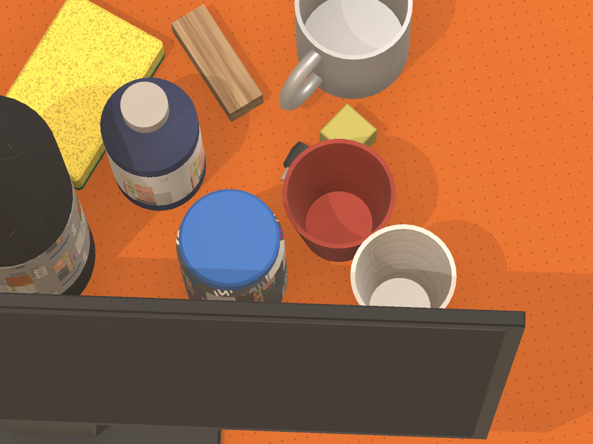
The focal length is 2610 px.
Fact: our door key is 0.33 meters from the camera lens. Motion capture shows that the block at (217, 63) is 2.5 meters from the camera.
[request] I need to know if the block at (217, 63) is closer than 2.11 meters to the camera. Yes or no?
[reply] No.
